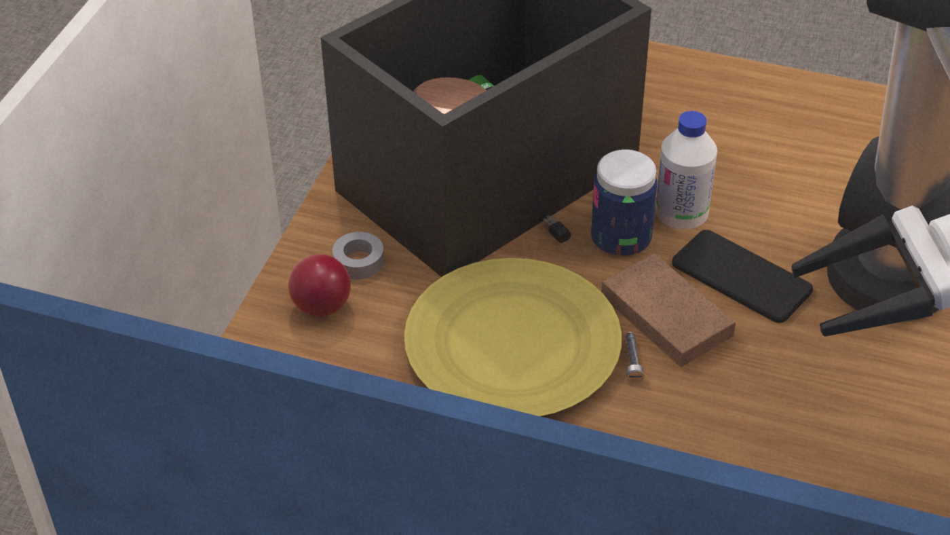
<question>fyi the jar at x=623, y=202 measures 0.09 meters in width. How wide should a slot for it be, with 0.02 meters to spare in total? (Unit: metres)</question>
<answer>0.11 meters</answer>
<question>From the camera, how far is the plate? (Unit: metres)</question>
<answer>2.21 meters</answer>
